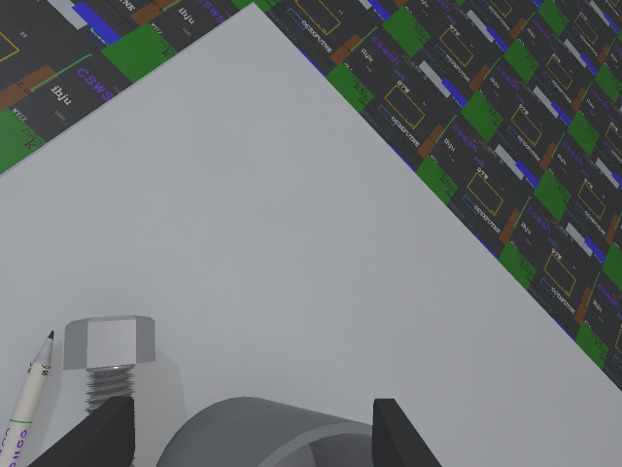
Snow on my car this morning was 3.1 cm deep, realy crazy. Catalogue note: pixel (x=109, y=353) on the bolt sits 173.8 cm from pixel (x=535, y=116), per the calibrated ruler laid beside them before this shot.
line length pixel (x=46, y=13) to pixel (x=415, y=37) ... 104.2 cm
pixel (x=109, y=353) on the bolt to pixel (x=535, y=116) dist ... 173.8 cm
